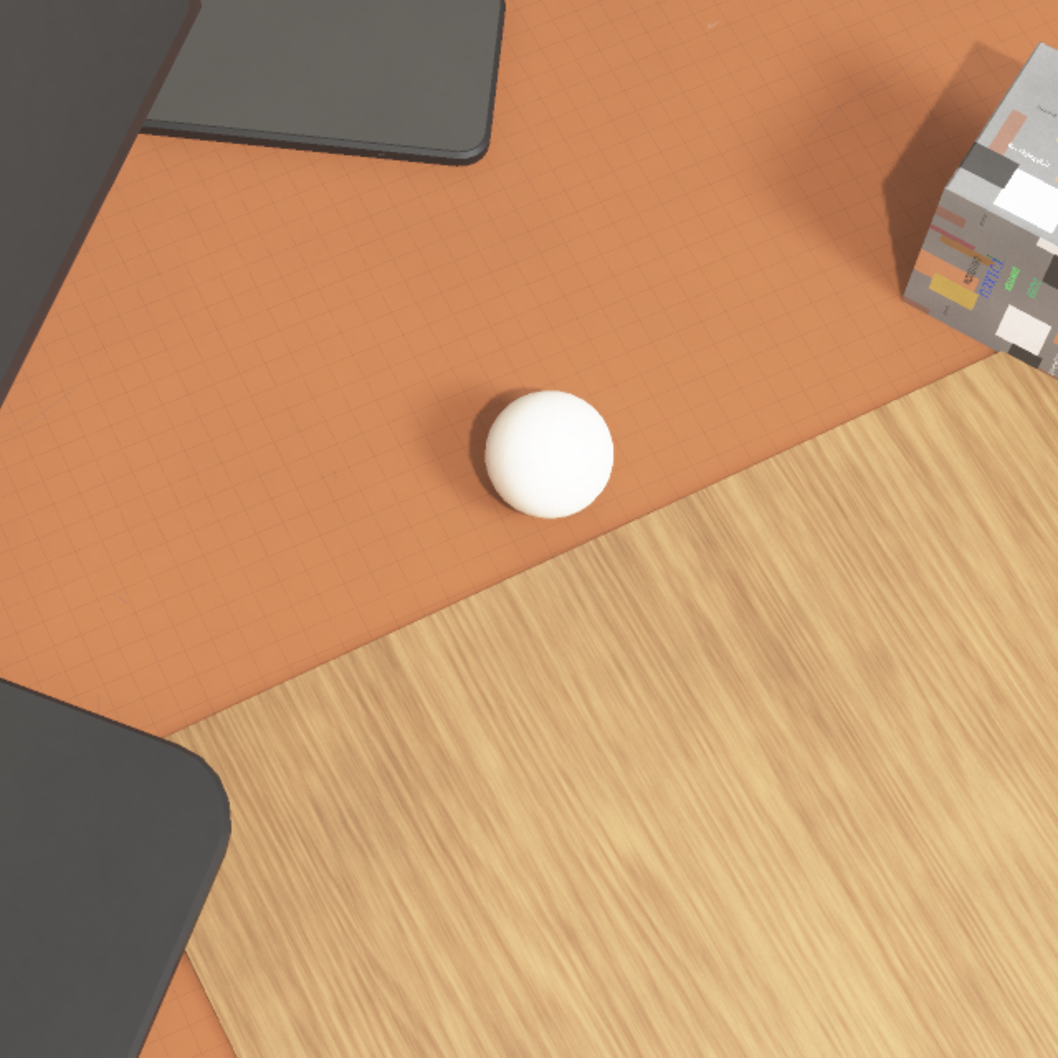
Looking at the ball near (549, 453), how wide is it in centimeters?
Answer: approximately 3.9 cm
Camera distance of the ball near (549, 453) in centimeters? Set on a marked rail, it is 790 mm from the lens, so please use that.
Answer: 79 cm
